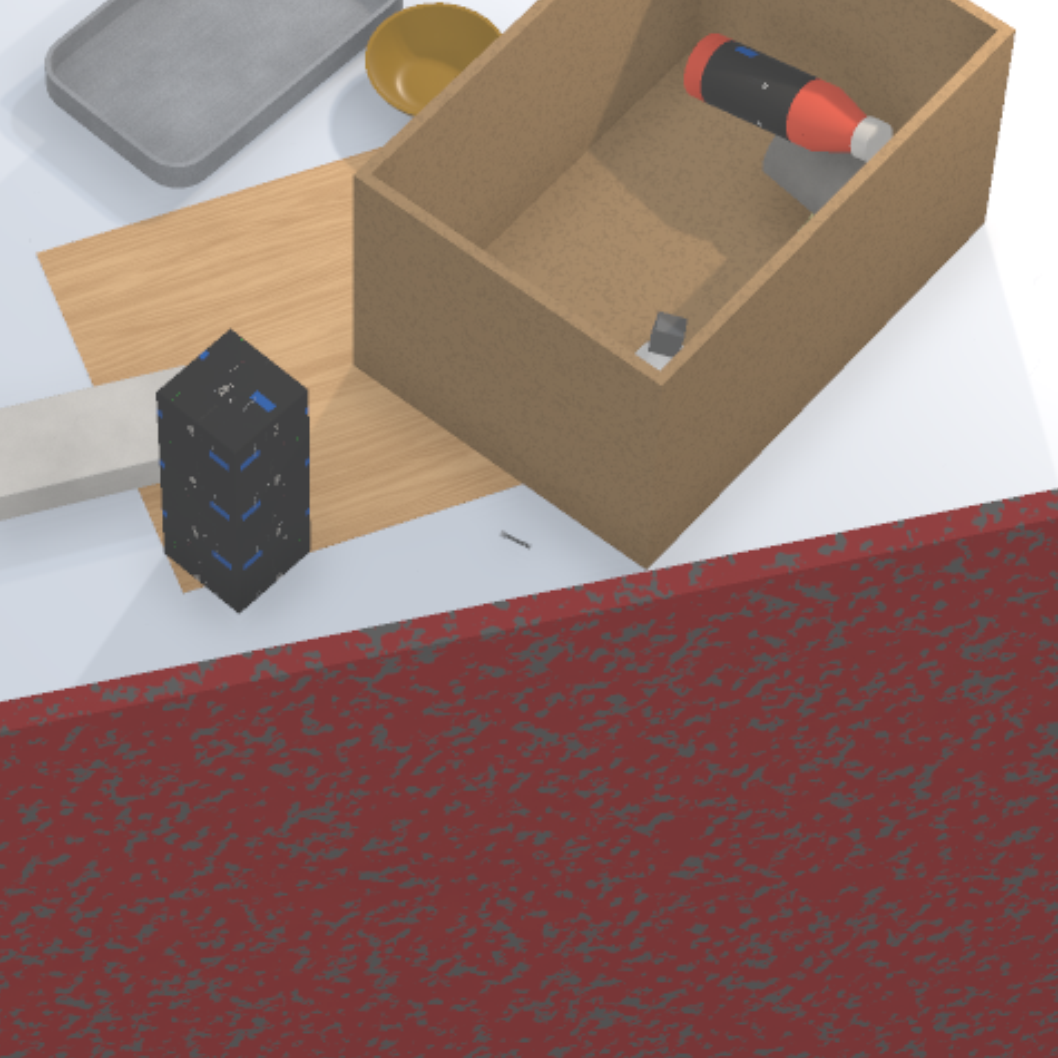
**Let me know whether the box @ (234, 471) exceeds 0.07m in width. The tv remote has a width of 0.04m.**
Yes

